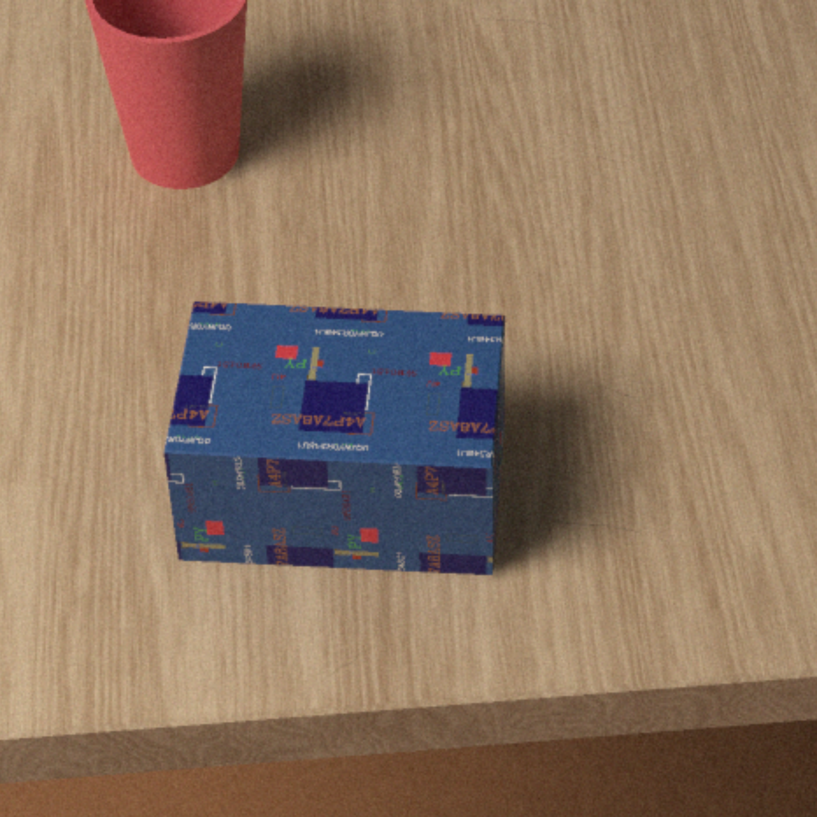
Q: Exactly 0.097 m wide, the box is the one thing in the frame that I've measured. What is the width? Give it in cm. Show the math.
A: Actual span = 9.7 cm (as stated)
There's nothing to calculate: the width is 9.7 cm.
